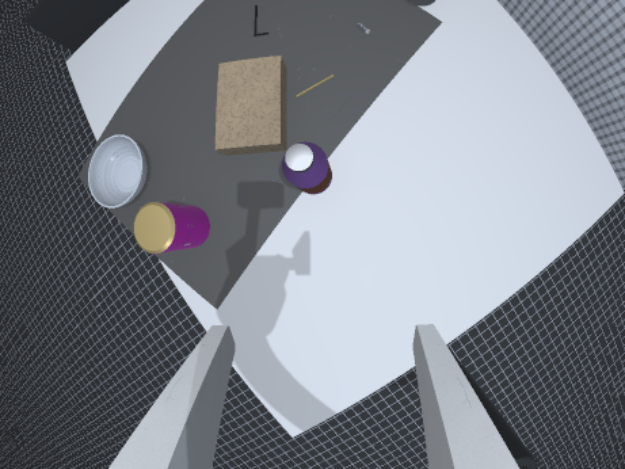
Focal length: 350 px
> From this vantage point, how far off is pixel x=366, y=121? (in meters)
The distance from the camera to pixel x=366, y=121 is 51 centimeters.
0.51 m
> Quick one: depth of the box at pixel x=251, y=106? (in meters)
0.478 m
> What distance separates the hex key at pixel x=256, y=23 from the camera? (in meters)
0.522 m
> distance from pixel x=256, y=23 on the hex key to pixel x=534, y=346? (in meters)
1.561 m
